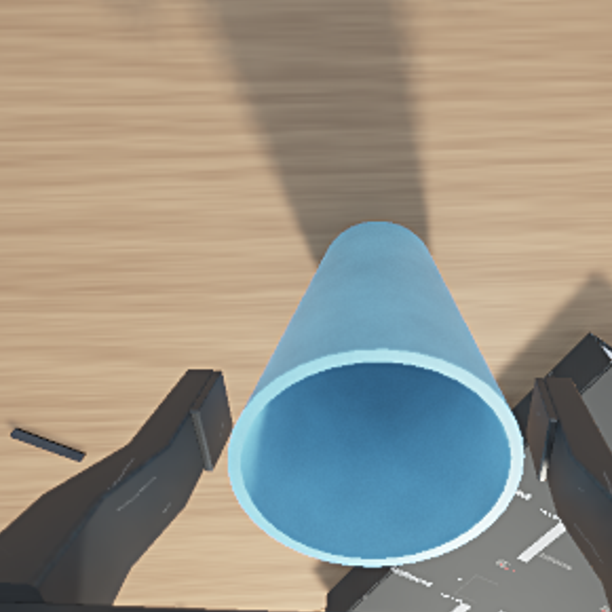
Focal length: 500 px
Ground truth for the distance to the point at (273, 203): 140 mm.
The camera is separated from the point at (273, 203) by 140 mm.
